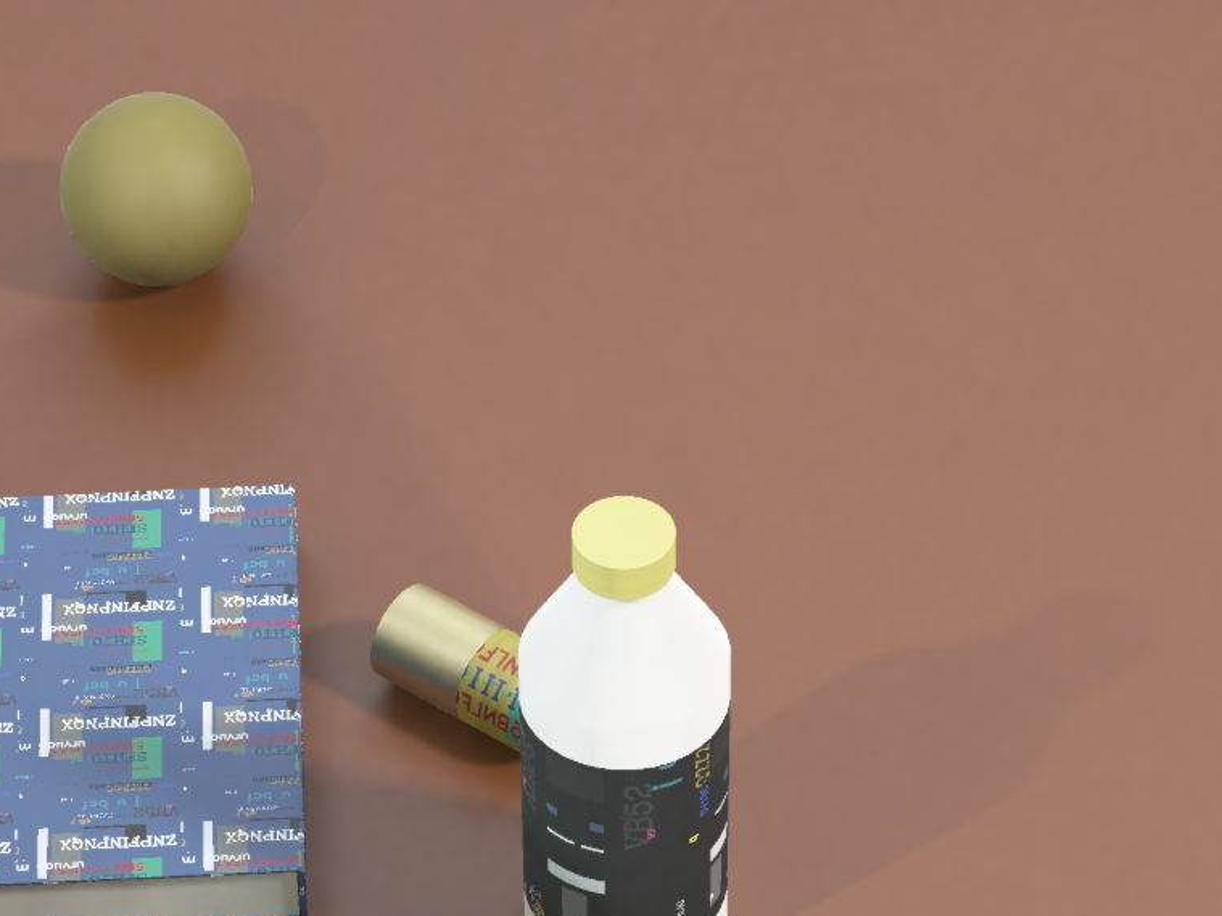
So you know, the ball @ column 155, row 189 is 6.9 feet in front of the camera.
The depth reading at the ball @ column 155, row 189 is 6.9 feet.
